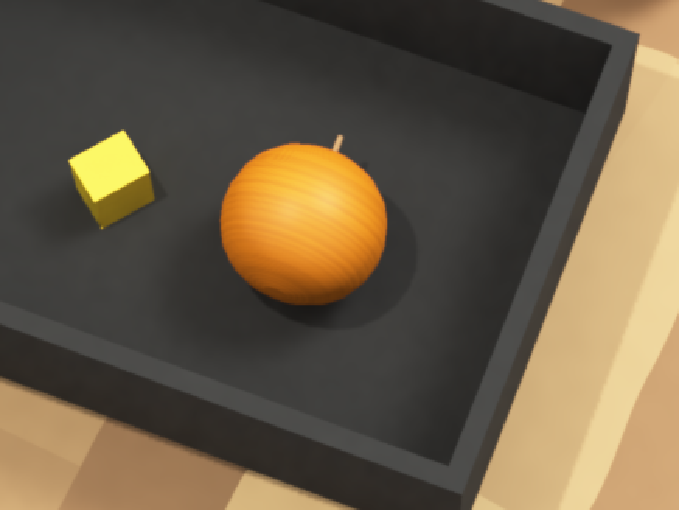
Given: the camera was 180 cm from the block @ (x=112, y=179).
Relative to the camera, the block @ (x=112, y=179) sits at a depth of 180 cm.
